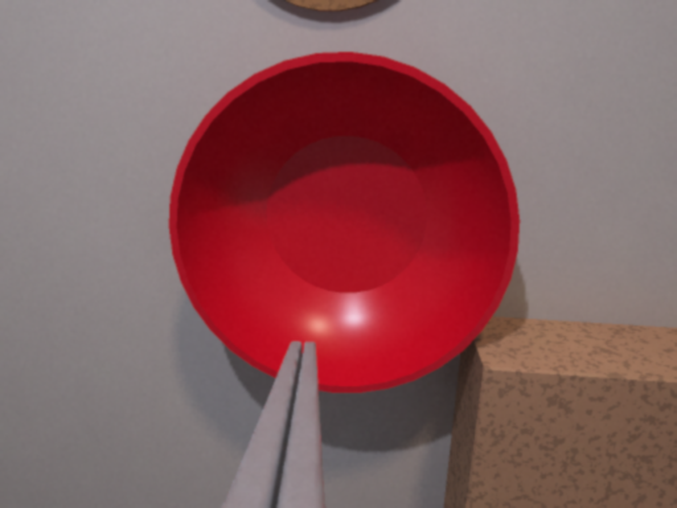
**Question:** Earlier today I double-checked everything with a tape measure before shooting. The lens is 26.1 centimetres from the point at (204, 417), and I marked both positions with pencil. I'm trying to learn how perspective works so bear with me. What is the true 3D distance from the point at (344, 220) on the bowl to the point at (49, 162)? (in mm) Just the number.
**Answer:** 129

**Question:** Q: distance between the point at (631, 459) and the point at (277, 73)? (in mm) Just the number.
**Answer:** 186

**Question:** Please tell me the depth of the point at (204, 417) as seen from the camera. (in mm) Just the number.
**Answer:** 261

